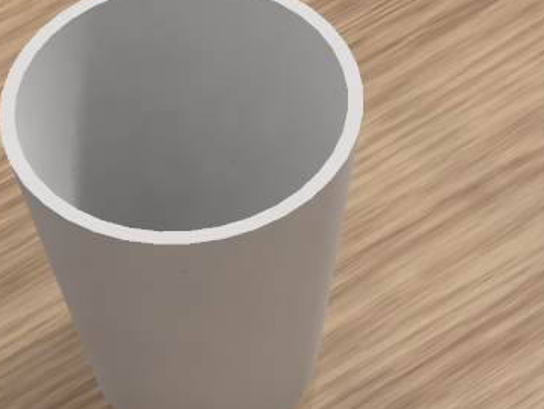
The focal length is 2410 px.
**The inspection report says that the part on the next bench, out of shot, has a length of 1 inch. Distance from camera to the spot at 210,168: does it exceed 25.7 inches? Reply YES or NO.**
NO.

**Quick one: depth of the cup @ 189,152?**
Maybe 20.4 inches.

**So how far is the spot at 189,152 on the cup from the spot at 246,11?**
About 1.7 inches.

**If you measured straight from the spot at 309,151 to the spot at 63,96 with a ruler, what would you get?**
That's roughly 2.1 inches.

